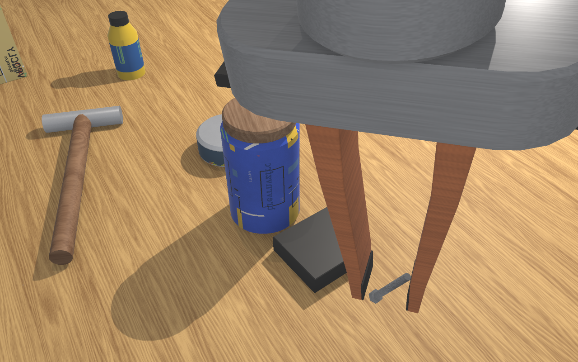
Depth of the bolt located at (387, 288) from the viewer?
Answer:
approx. 27.1 cm
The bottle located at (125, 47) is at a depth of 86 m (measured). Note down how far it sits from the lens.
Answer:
That 86 m doesn't fit this picture. I'd estimate 86 cm.
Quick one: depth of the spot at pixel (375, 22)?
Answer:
approx. 13.1 cm
